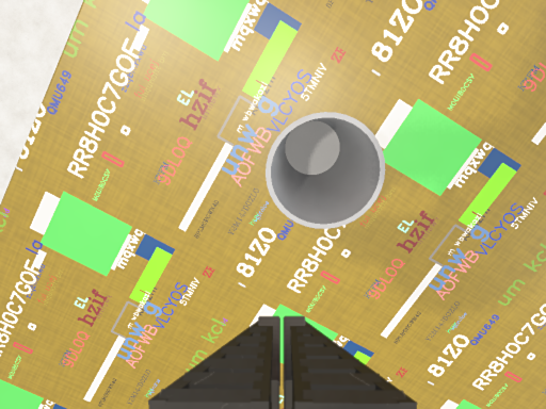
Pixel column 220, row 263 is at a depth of 353 mm.
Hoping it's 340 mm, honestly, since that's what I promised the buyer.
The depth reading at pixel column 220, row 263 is 353 mm.
